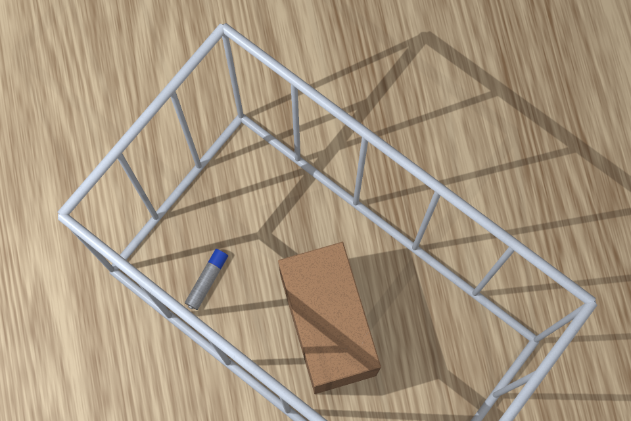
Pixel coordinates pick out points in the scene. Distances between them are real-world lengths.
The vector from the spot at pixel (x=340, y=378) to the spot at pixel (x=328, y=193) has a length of 15 cm.
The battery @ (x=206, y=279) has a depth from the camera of 79 cm.
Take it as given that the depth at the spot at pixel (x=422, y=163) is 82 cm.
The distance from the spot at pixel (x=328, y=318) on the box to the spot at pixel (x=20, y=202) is 25 cm.
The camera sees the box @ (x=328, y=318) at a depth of 73 cm.
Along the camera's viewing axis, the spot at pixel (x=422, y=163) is 82 cm out.
